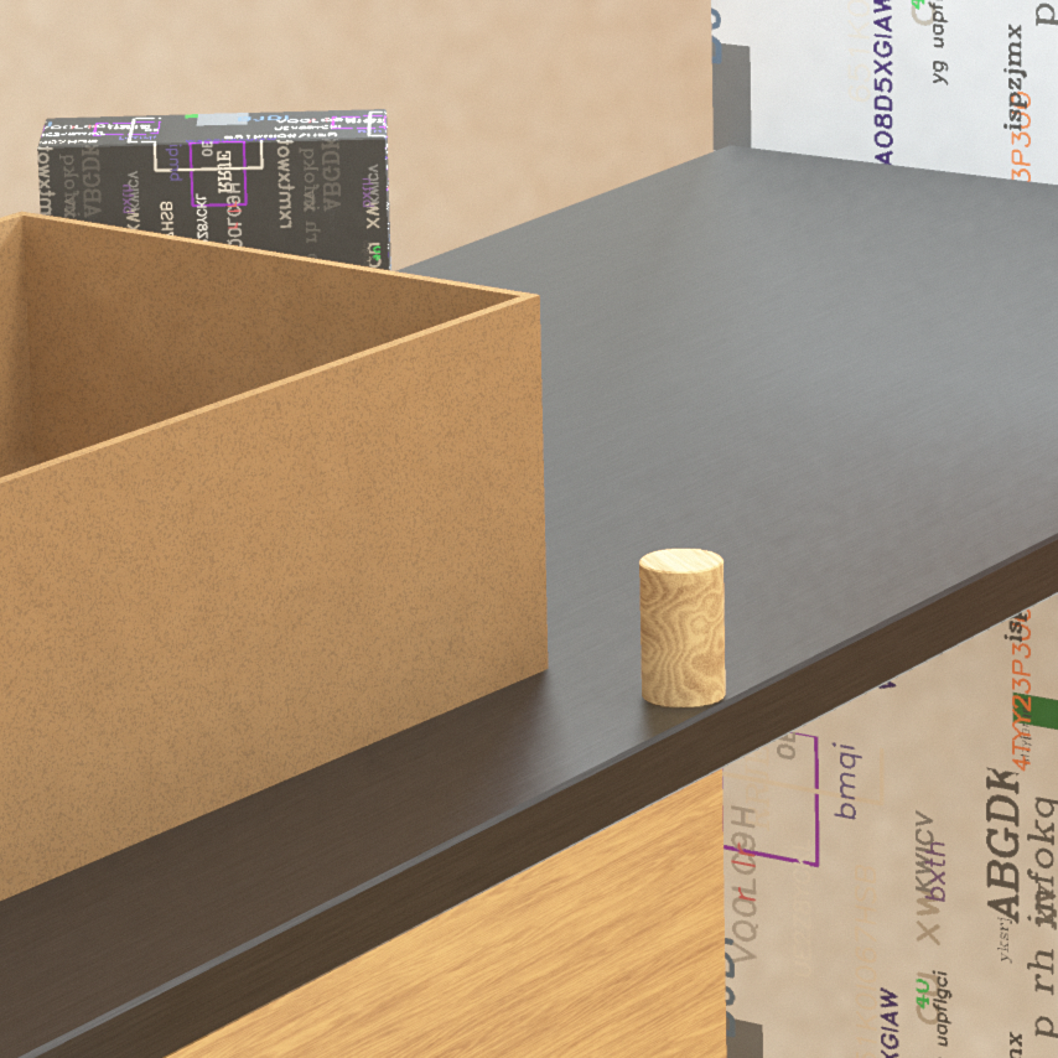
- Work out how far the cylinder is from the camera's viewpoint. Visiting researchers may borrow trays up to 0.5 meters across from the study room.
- Around 2.67 meters
